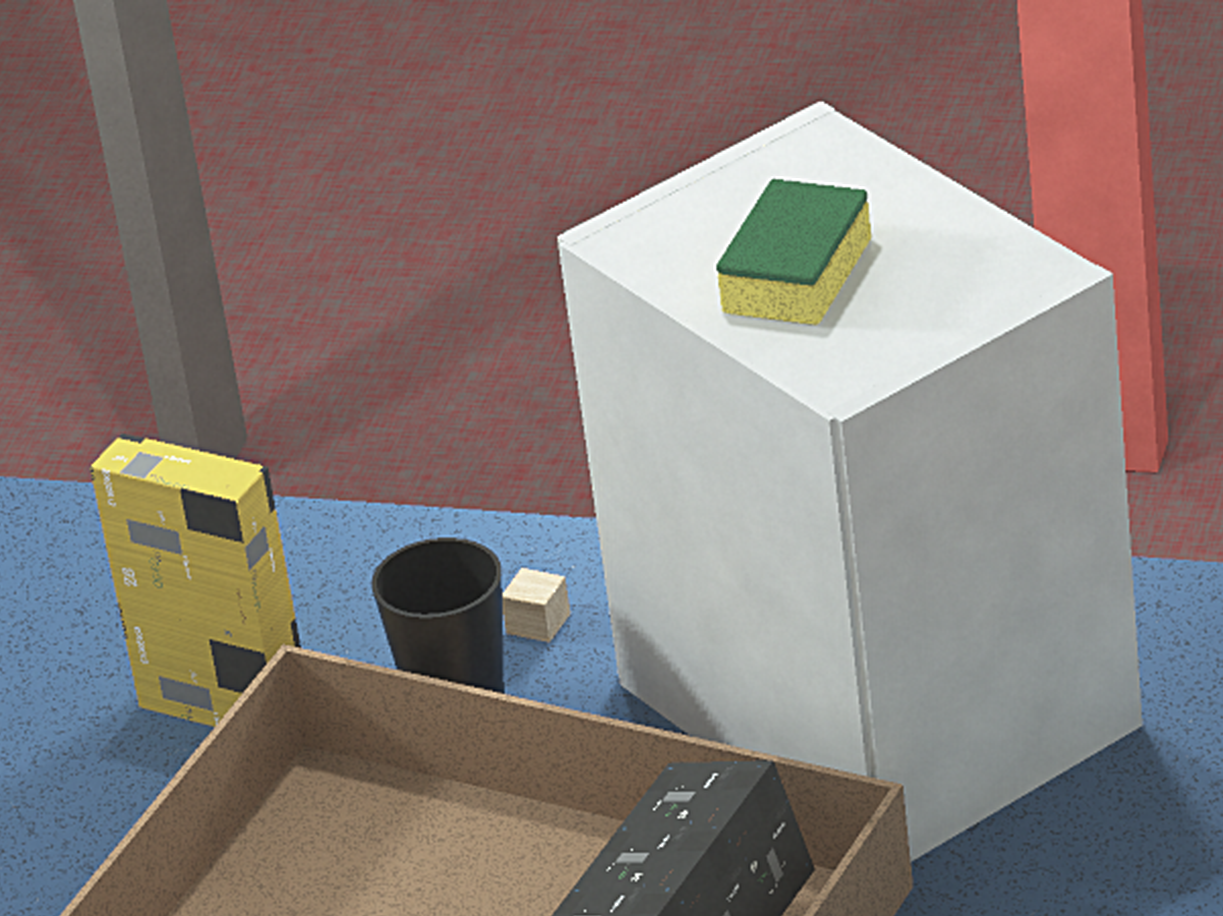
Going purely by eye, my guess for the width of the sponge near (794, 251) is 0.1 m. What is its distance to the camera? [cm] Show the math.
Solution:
Actual span: about 7.0 cm
Opposite edges: (732, 243), (857, 259)
Span in pixels = sqrt((857 - 732)^2 + (259 - 243)^2) = 126 px
Focal length: about 5650 px
Distance from the camera = focal length * actual span / span in pixels = 5650 * 7.0 / 126 = 313.9 cm
